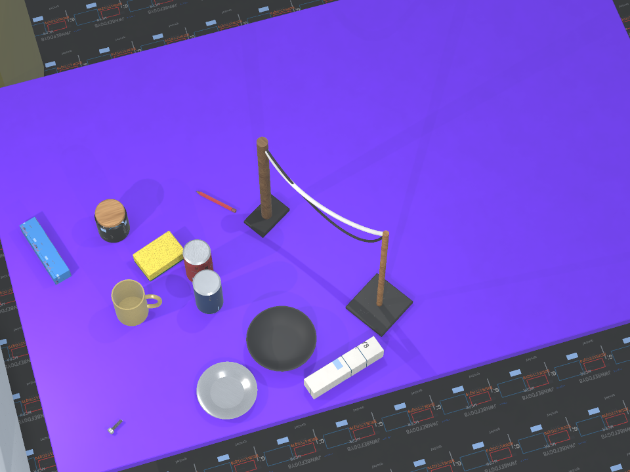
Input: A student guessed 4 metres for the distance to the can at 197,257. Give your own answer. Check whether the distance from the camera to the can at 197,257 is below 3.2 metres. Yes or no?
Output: no
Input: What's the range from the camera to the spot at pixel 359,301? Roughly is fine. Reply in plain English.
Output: Depth: 3.9 metres.
